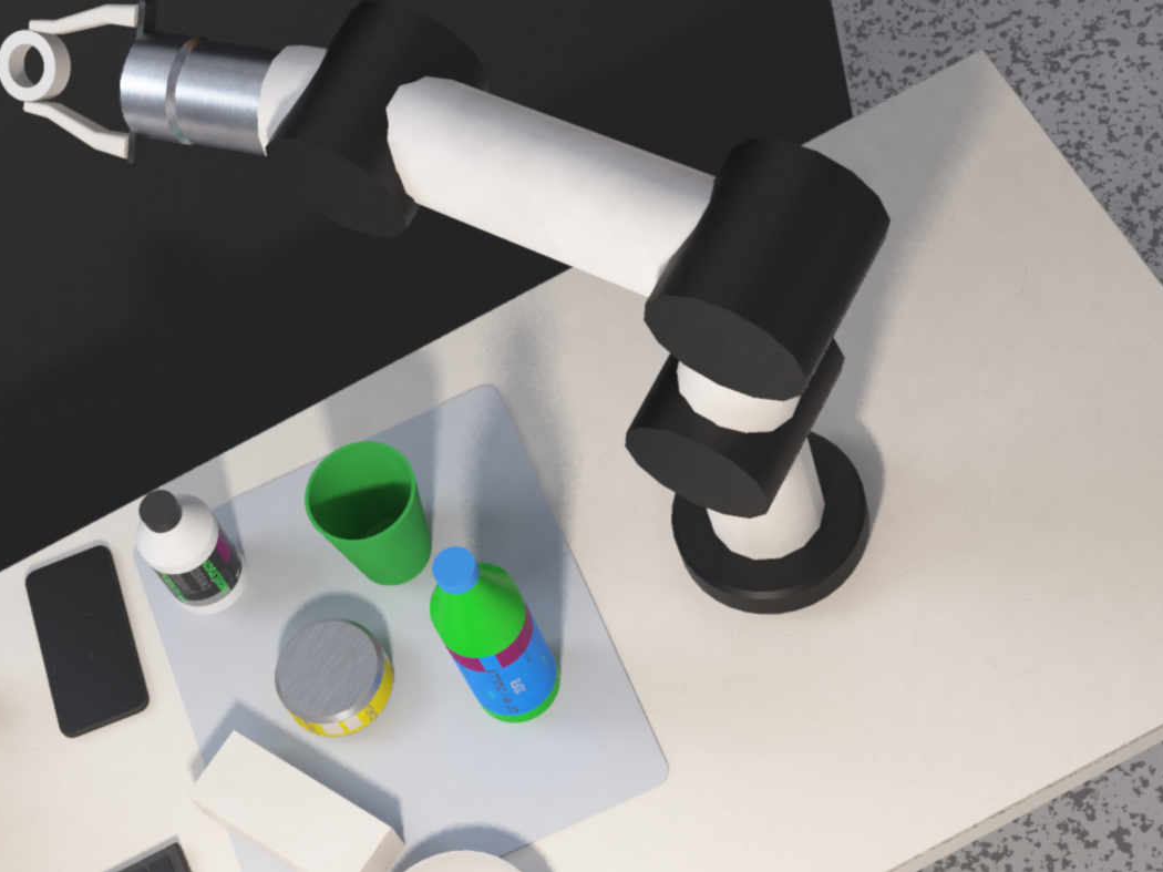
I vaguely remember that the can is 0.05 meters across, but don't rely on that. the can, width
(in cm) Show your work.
Depth ≈ 198.3 cm
Endpoints: (285, 708), (381, 647)
Span in the image = √((381 − 285)² + (708 − 647)²) = 114 px
Focal length ≈ 2670 px
Physical span = depth × span in the image / focal length = 198.3 × 114 / 2670 = 8.5 cm
